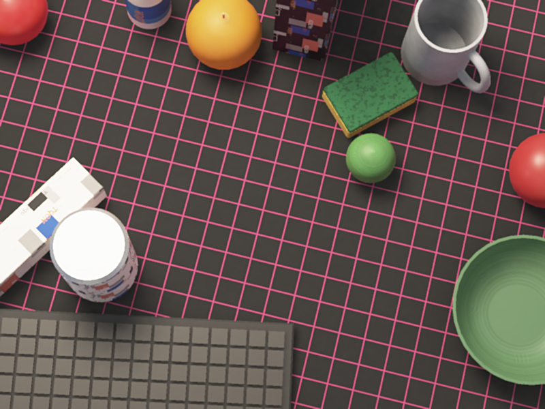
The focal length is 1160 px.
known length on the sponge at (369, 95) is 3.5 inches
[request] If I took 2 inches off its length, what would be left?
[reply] 1.5 inches
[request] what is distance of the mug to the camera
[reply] 49.8 inches
